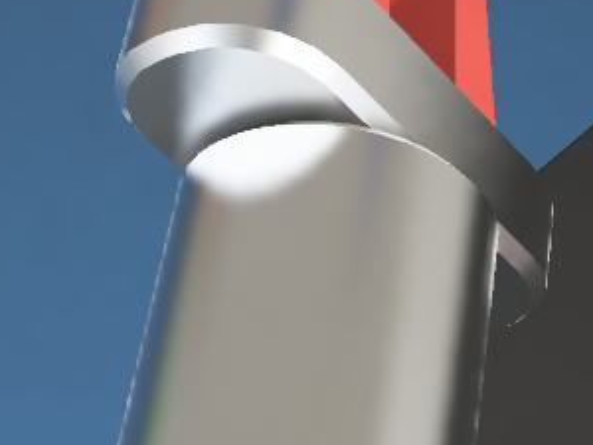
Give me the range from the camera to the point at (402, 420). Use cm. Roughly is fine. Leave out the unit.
31
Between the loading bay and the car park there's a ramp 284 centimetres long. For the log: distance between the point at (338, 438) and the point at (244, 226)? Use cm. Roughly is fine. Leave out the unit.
5
